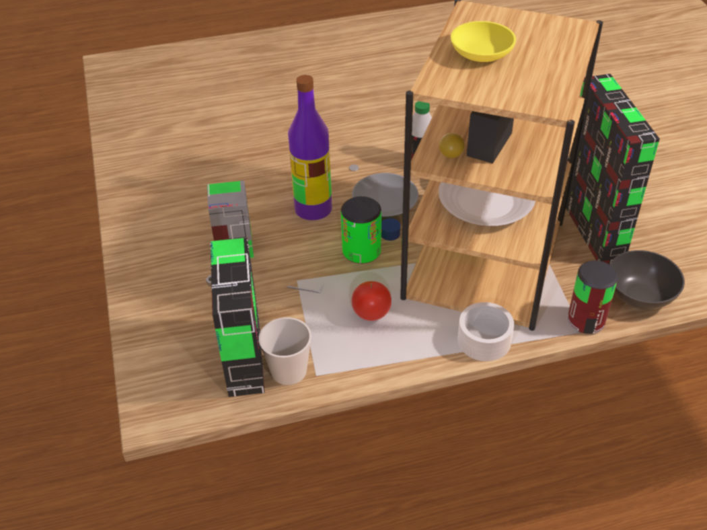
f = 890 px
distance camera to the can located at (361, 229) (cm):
161
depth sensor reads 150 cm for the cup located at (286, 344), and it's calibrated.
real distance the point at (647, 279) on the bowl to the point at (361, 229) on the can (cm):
53
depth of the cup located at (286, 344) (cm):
150
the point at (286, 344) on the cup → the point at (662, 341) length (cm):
164
